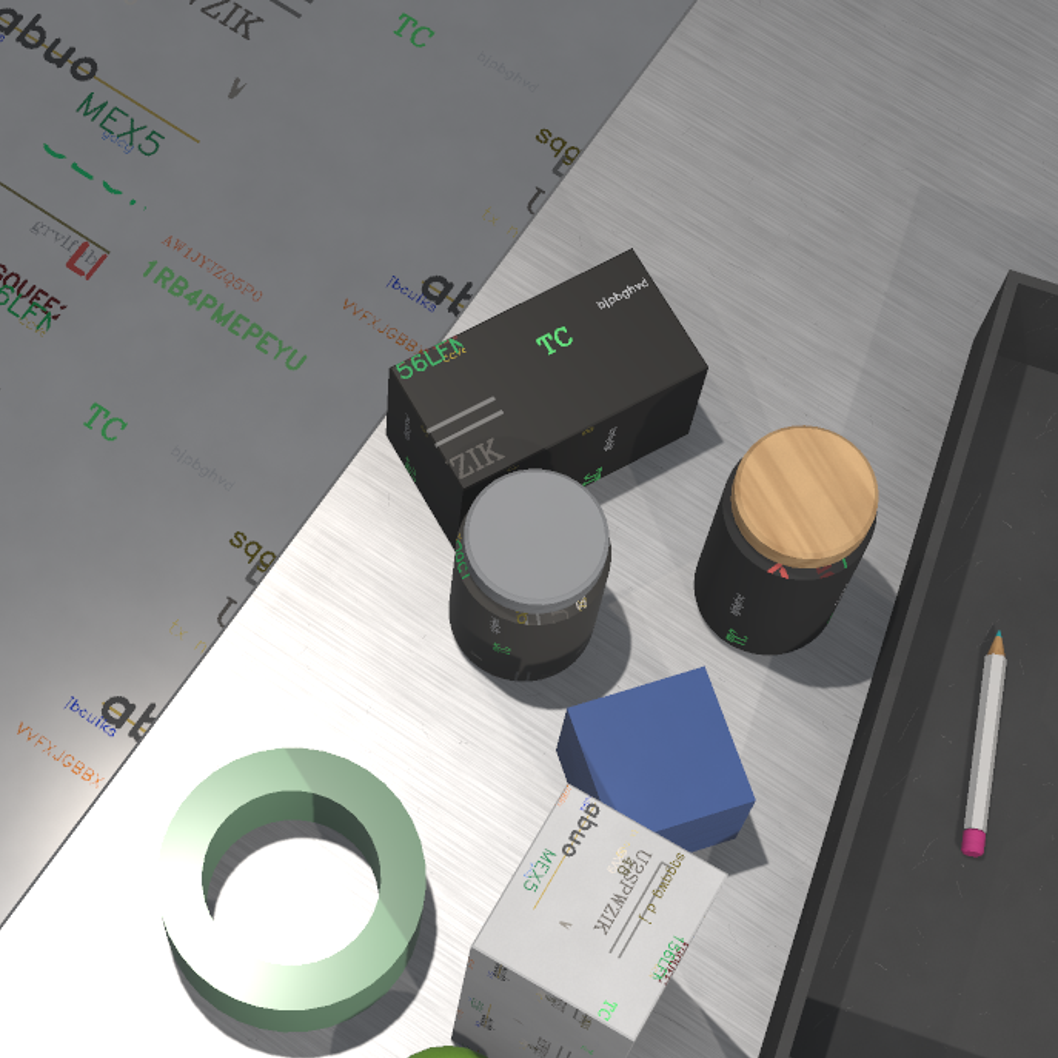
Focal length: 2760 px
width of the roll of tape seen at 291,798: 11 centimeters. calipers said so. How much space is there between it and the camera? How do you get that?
Actual size ≈ 11.0 cm (given)
Edge pixels: (157, 890), (424, 890)
Size in pixels = 424 - 157 = 267 px
Distance = focal length × actual size / size in pixels = 2760 × 11.0 / 267 = 113.7 cm
